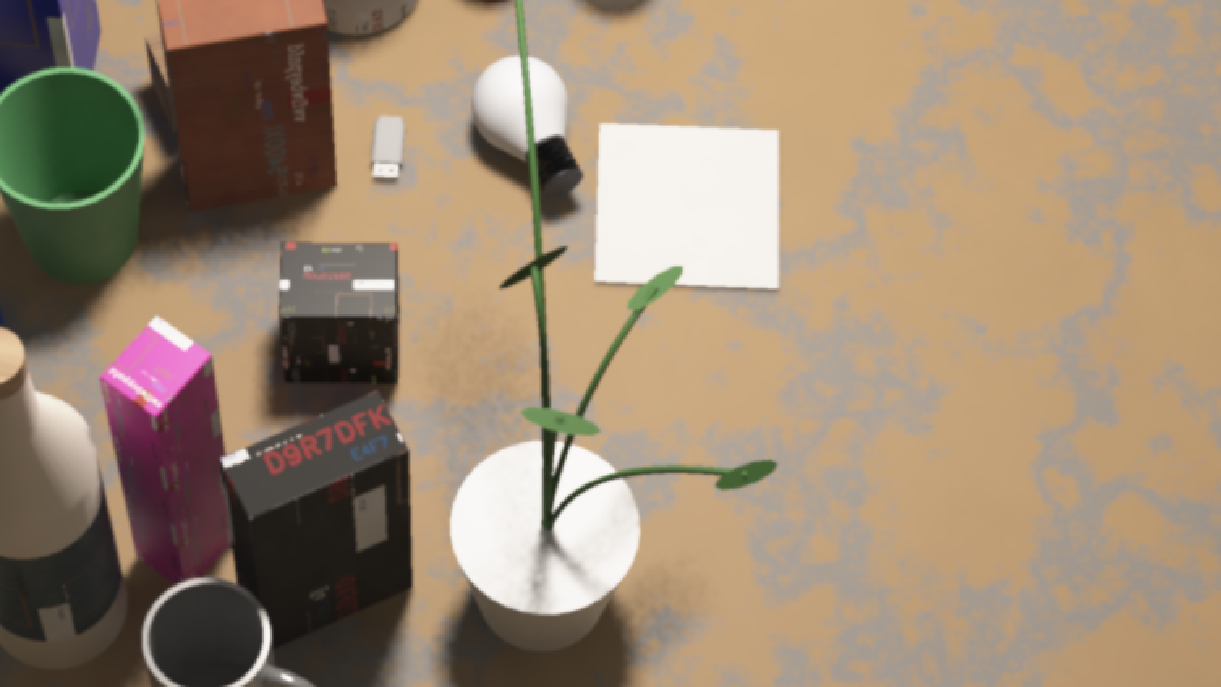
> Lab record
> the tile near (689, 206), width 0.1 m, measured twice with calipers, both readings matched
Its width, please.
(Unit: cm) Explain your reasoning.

Physical span: about 10.0 cm (from the question)
So the width is 10.0 cm.
